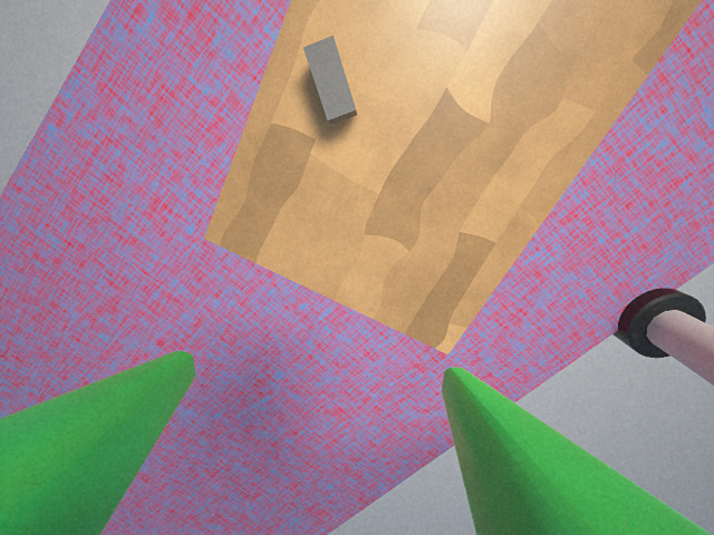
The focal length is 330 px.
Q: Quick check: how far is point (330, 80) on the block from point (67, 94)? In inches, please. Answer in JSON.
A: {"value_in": 11.5}
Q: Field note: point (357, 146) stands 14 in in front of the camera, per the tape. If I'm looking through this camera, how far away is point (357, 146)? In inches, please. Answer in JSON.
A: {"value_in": 14}
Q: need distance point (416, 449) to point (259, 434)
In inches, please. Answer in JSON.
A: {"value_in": 9.4}
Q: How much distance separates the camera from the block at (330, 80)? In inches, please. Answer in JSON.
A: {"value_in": 11.7}
